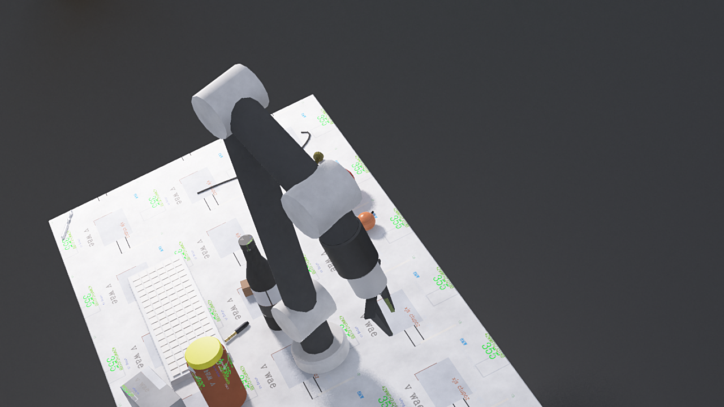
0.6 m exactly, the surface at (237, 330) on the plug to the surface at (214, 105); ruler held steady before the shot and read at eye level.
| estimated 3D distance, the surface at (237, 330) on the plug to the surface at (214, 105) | 0.6 m |
